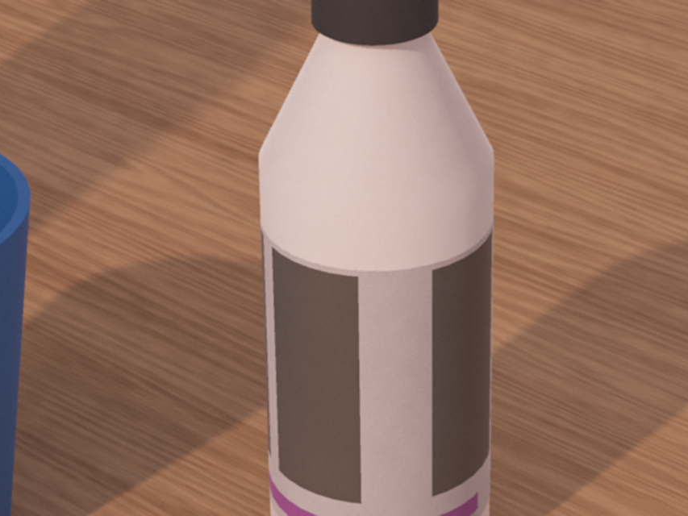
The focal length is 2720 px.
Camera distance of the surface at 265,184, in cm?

approx. 64.9 centimeters

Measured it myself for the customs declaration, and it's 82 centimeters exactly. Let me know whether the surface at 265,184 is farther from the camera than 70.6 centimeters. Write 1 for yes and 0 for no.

1

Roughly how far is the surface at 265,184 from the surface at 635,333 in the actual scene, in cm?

approx. 23.7 centimeters

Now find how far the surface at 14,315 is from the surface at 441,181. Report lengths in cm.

approx. 14.3 centimeters

